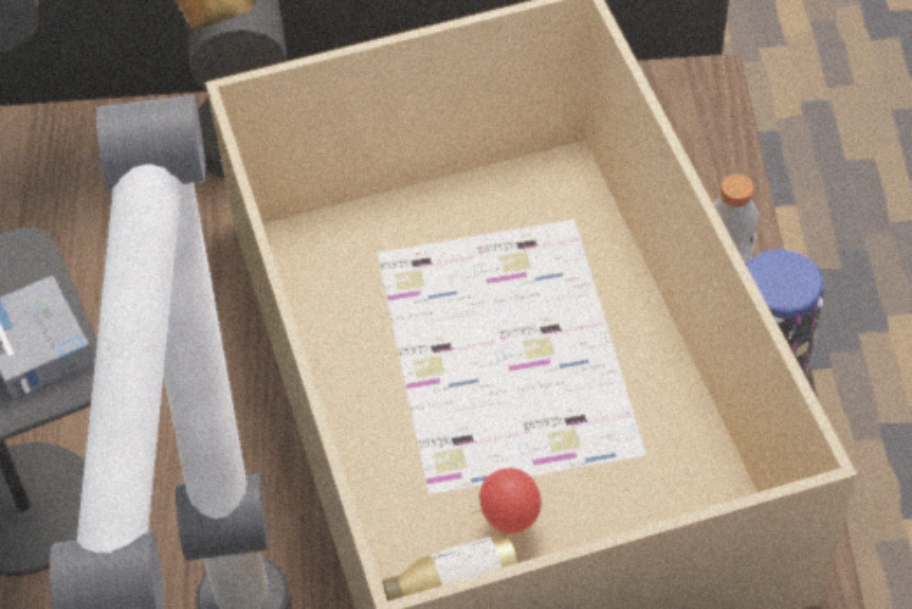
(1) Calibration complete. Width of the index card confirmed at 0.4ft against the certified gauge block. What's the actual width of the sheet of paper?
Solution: approximately 0.7ft
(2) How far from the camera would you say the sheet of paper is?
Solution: approximately 6ft
